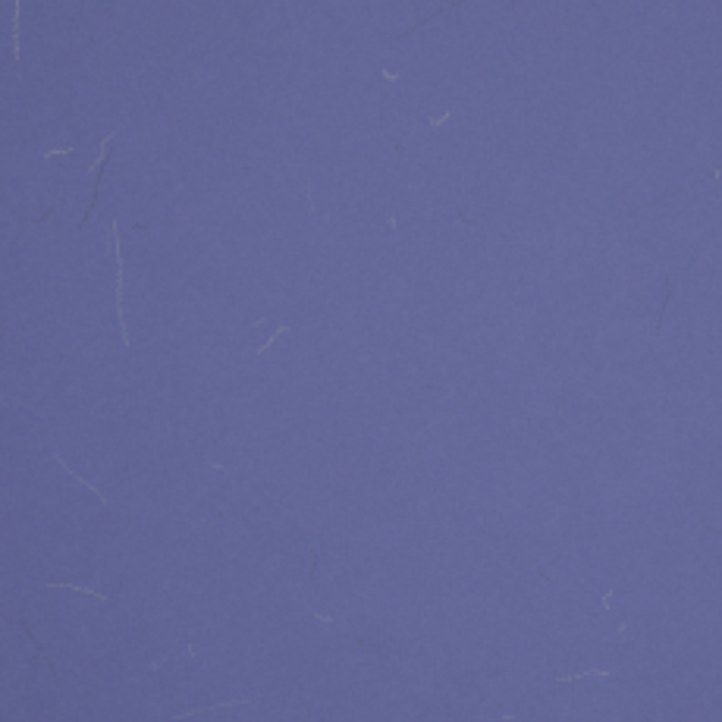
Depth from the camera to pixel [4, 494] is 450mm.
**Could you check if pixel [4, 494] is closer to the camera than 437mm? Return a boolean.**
False

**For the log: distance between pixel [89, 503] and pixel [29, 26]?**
167mm

